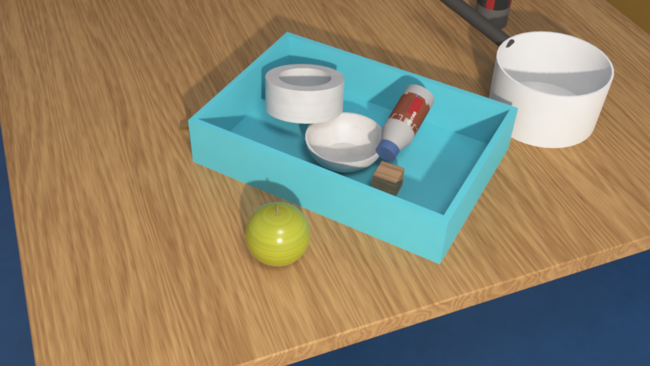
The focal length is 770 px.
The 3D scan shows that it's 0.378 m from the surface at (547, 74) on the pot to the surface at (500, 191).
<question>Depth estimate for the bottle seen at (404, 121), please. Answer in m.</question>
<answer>1.41 m.</answer>
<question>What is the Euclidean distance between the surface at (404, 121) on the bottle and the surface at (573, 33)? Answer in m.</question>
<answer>0.684 m.</answer>
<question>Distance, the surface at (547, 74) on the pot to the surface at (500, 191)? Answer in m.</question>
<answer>0.378 m.</answer>
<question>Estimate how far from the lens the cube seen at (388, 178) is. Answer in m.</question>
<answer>1.392 m.</answer>
